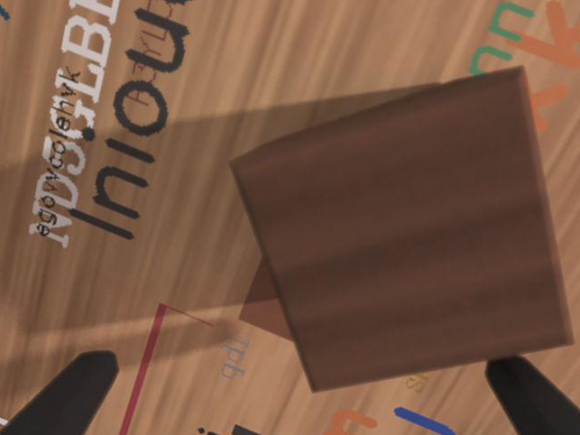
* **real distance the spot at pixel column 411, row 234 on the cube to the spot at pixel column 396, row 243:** 3 mm
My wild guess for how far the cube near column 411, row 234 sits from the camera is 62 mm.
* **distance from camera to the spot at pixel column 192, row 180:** 113 mm
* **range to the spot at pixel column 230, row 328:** 124 mm
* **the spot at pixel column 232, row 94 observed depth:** 106 mm
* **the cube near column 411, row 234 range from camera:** 64 mm
